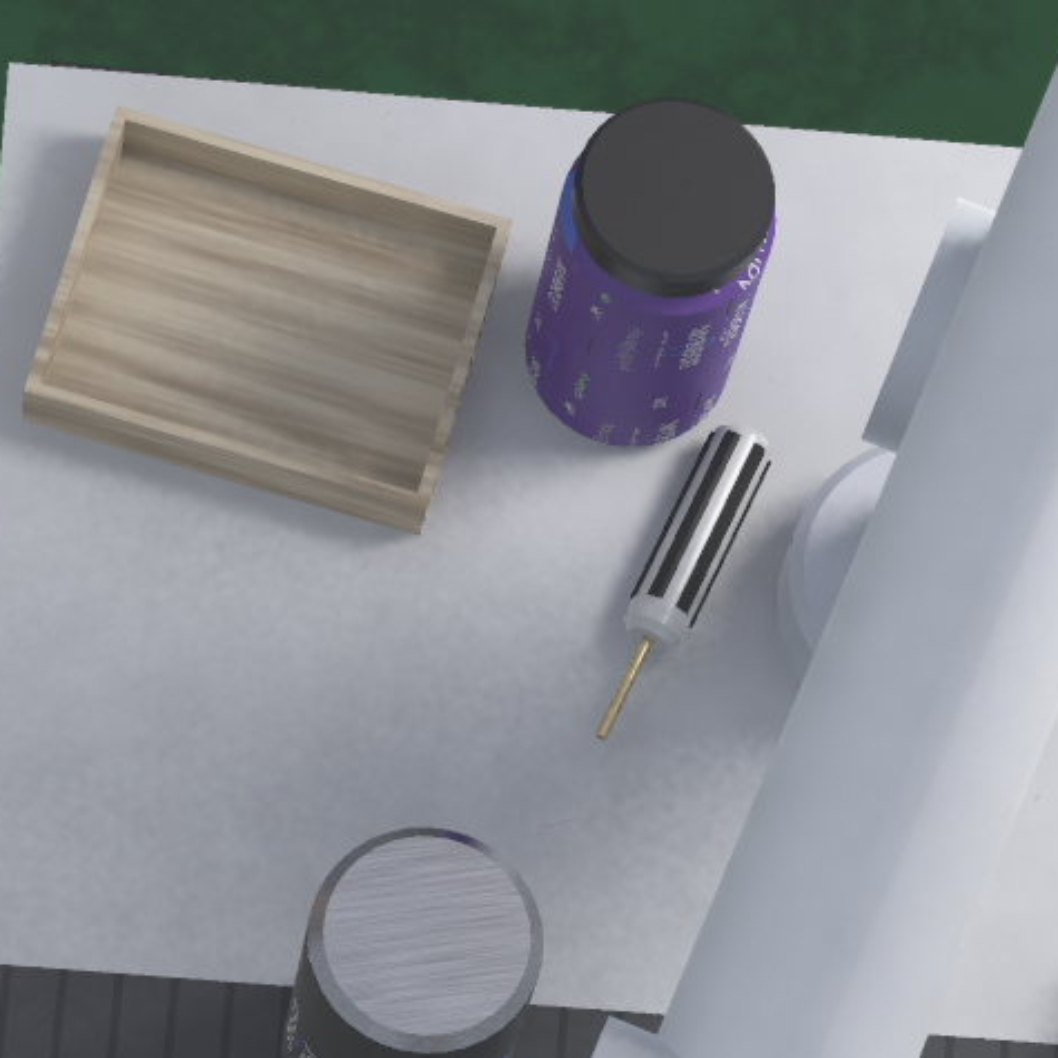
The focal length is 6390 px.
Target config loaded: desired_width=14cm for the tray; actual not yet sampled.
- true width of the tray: 13cm
